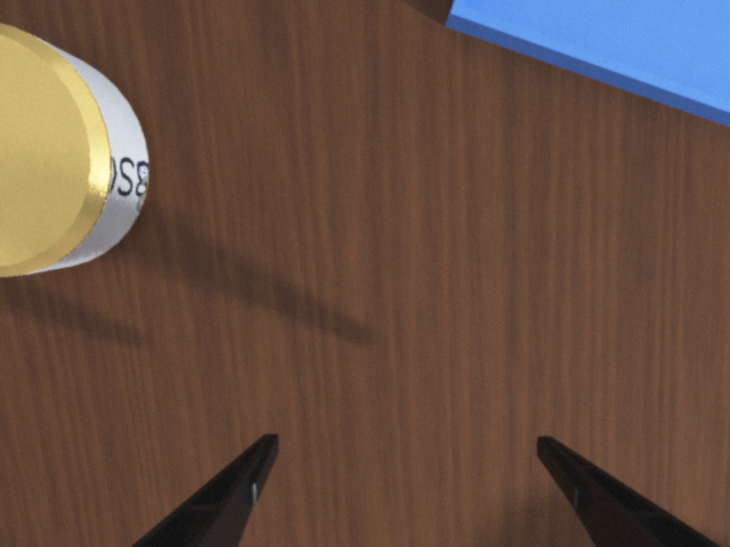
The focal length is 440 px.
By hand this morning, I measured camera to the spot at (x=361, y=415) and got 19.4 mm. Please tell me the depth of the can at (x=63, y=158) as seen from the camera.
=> Depth: 14.5 centimeters.
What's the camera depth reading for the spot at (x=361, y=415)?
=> I think there's been a mix-up: it looks like 19.4 centimeters, not 19.4 mm.
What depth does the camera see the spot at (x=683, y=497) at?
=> Approximately 19.8 centimeters.
